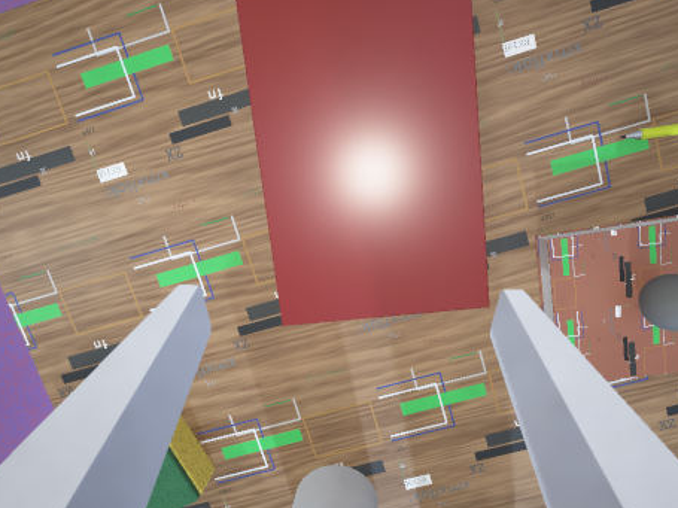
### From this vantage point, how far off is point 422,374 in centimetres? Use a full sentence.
Relative to the camera, point 422,374 sits at a depth of 34.2 centimetres.

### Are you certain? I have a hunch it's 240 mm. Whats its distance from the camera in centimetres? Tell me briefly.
The scene depth at point 422,374 is 34.2 centimetres.

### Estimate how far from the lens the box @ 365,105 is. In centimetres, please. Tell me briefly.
The scene depth at the box @ 365,105 is 22.1 centimetres.

